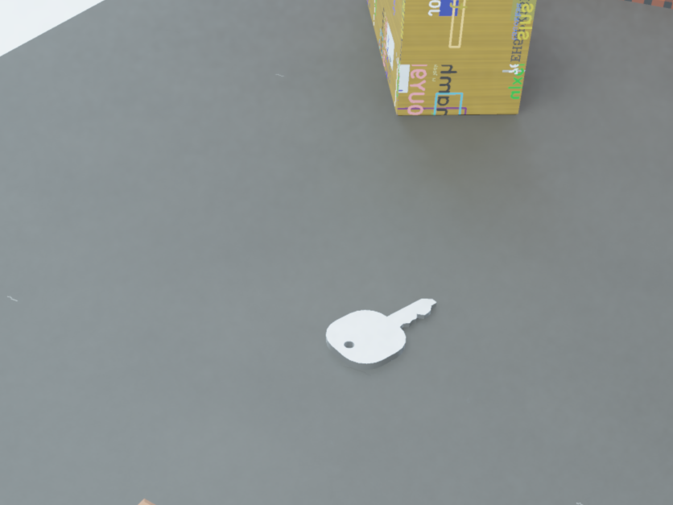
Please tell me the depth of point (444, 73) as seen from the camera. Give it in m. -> Roughly 0.467 meters.
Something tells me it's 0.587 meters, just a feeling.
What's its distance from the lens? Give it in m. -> Roughly 0.467 meters.
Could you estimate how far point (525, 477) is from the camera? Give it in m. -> Roughly 0.29 meters.
